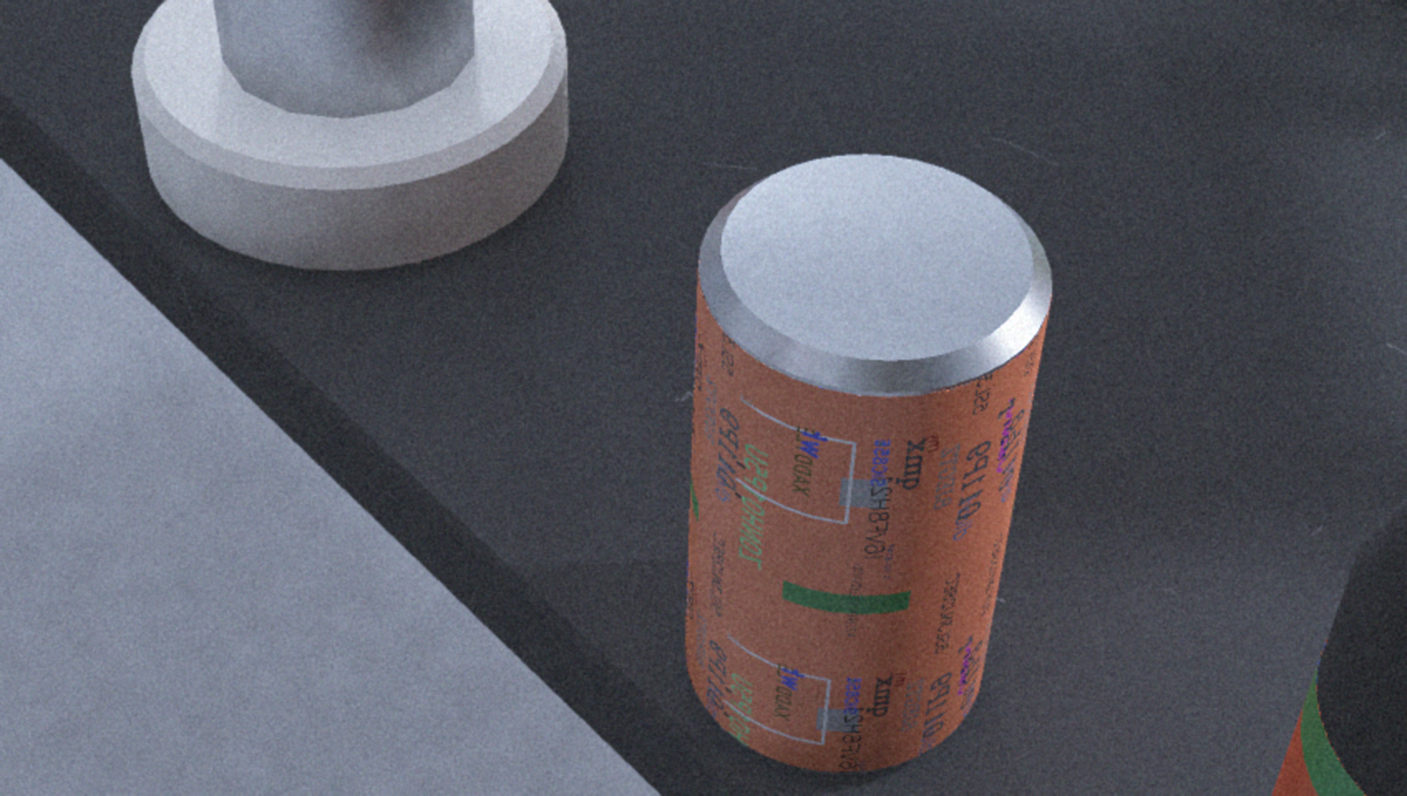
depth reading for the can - 0.406 meters
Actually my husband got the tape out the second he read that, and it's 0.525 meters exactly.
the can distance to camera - 0.525 meters
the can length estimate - 0.17 meters
